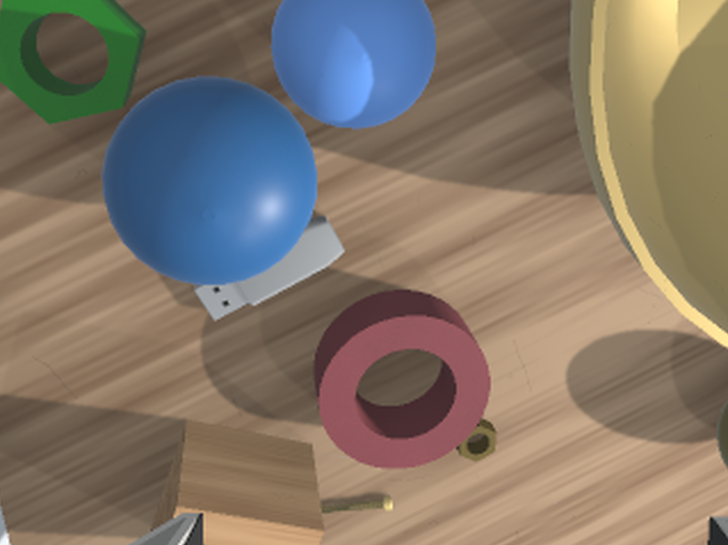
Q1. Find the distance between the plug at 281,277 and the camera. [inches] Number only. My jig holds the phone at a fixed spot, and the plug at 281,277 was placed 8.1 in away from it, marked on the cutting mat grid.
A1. 8.1

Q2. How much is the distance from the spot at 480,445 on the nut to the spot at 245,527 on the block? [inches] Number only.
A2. 3

